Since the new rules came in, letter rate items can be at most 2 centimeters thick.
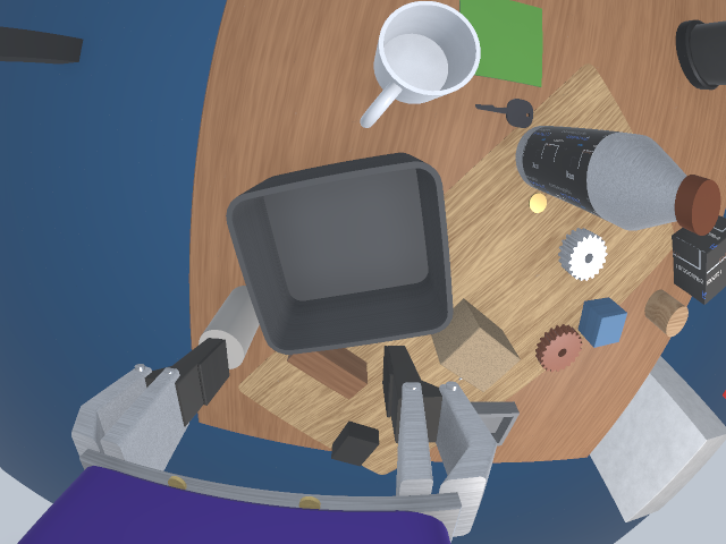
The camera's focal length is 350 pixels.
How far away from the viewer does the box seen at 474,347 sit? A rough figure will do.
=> 30 centimeters.
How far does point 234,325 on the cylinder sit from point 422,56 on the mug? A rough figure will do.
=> 28 centimeters.
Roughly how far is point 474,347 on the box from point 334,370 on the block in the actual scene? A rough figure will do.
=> 14 centimeters.
